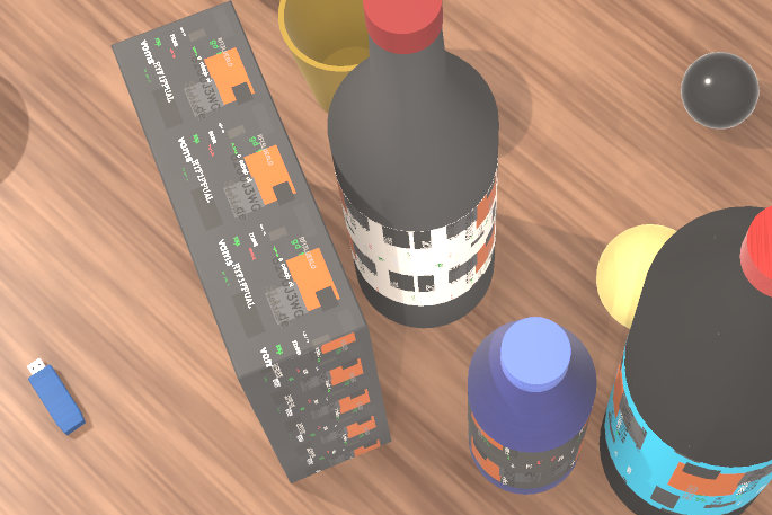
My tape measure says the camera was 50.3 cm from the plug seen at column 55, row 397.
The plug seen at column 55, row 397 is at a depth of 50.3 cm.
